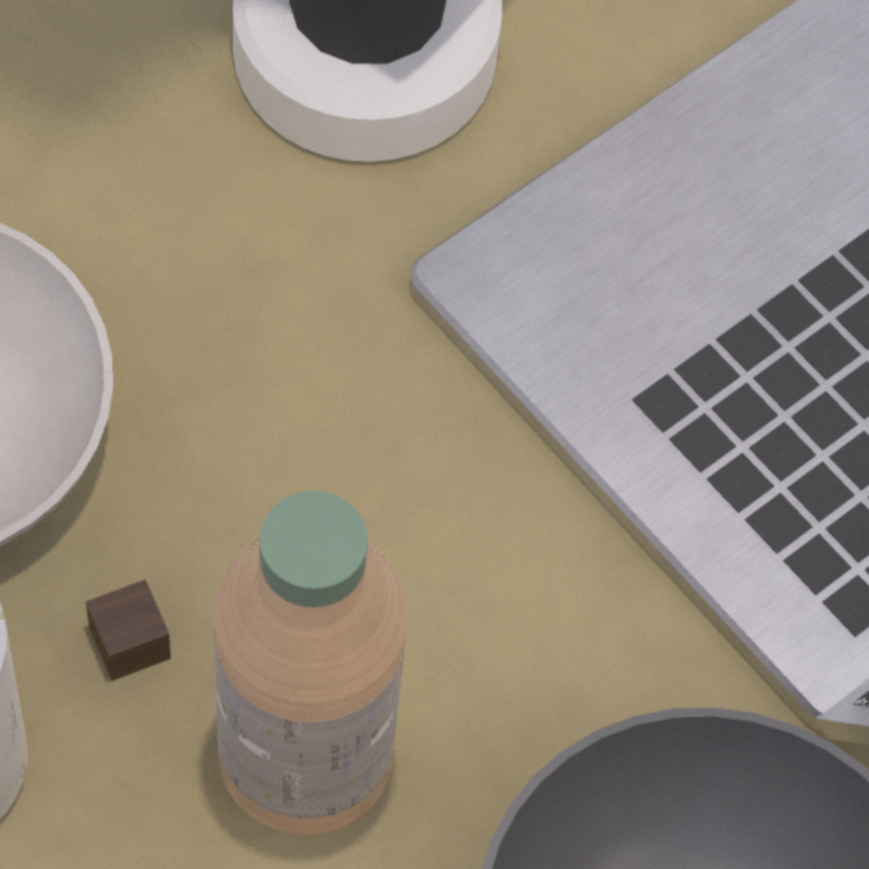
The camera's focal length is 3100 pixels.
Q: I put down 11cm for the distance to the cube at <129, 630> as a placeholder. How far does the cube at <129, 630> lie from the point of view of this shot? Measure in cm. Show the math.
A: Physical span ~ 2.3 cm
Edge pixels: (96, 642), (161, 617)
Apparent span = sqrt((161 - 96)**2 + (642 - 617)**2) = 70 px
Depth = focal length * physical span / apparent span = 3100 * 2.3 / 70 = 101.9 cm
